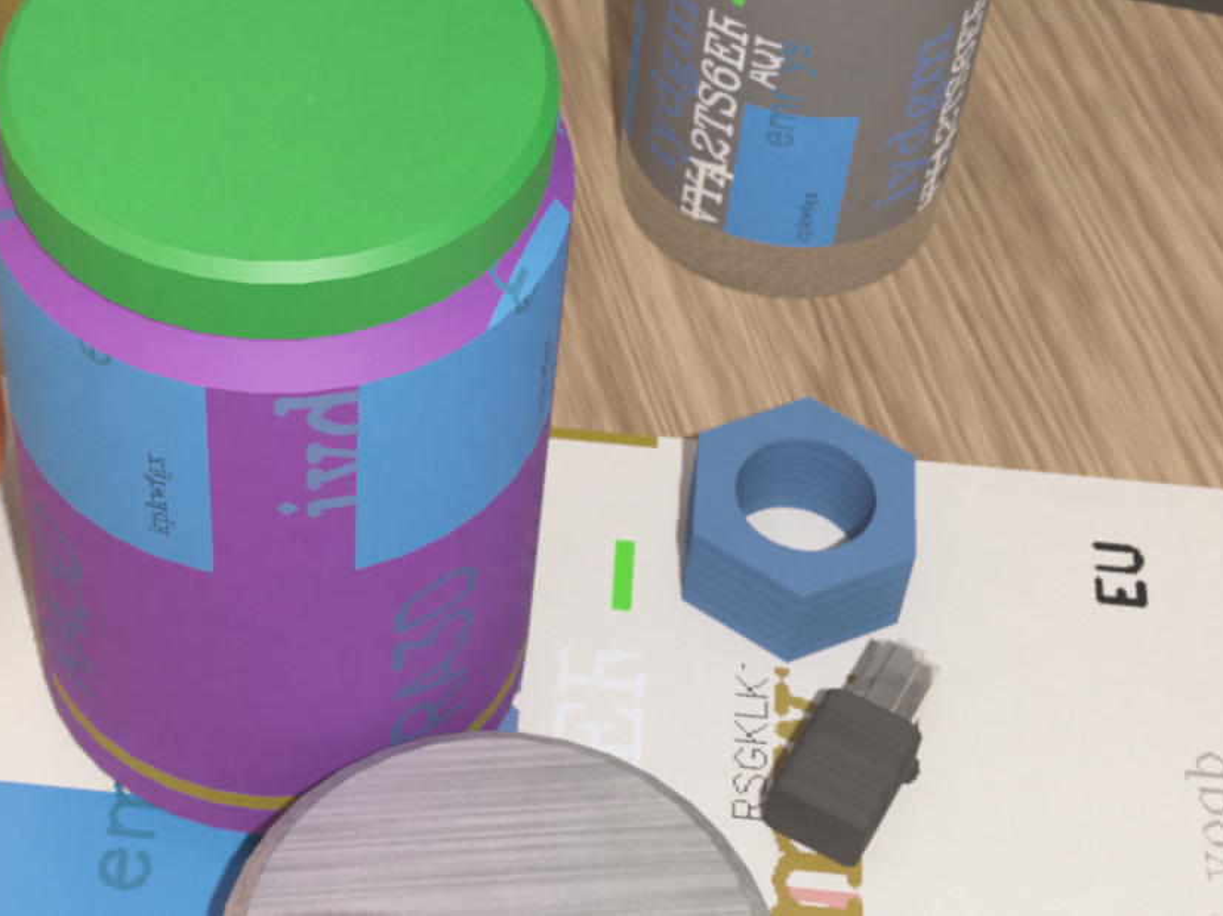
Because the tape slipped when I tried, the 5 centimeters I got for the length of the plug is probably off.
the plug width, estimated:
2 centimeters.
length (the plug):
4 centimeters.
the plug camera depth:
46 centimeters.
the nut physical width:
4 centimeters.
